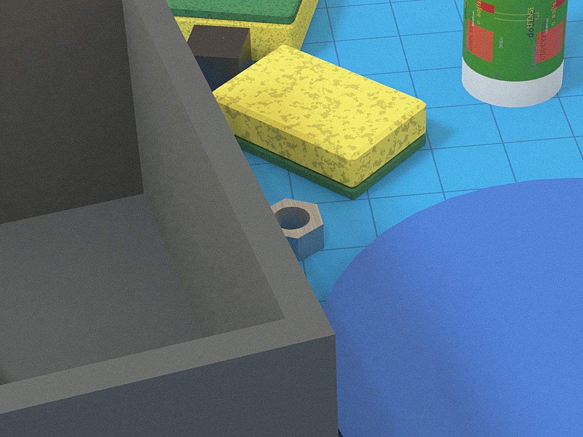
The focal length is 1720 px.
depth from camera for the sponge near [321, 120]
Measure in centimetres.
79 centimeters
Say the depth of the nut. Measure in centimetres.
76.3 centimeters
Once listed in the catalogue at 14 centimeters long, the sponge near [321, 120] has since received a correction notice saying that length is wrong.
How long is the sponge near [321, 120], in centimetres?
9.4 centimeters
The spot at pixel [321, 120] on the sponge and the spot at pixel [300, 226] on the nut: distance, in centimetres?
5.6 centimeters
